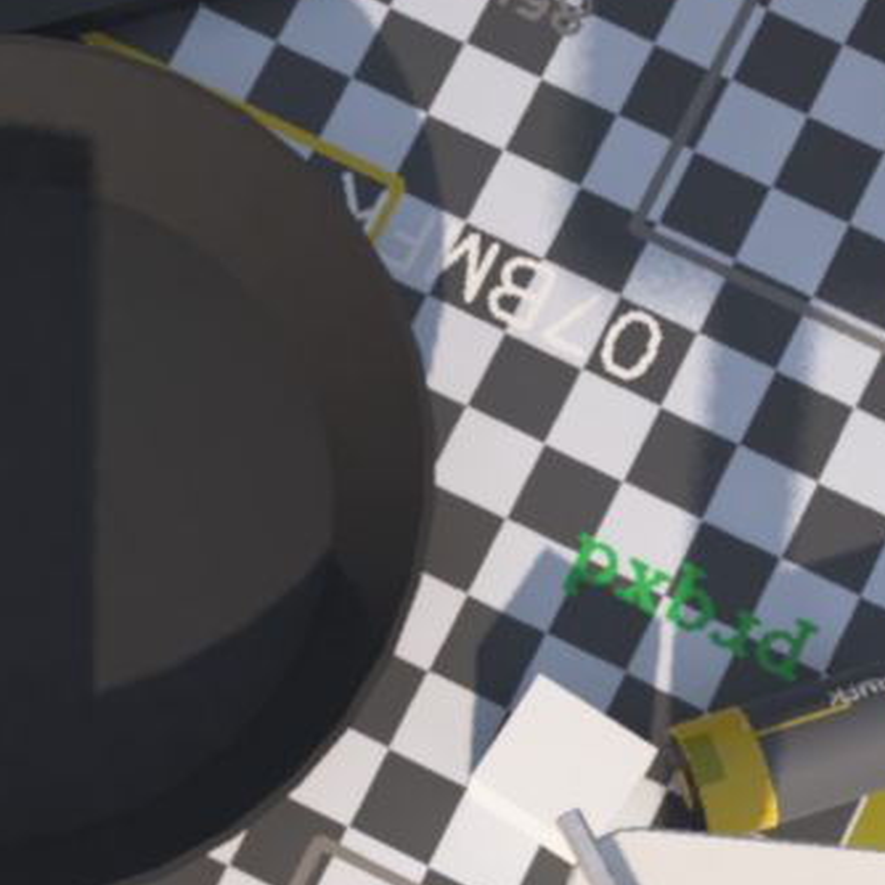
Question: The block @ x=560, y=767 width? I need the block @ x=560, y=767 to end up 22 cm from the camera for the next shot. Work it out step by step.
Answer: Depth ≈ 88.2 cm
Edge pixels: (502, 733), (620, 810)
Span in pixels = √((620 − 502)² + (810 − 733)²) = 141 px
Focal length ≈ 3390 px
Physical span = depth × span in pixels ÷ focal length = 88.2 × 141 ÷ 3390 = 3.7 cm
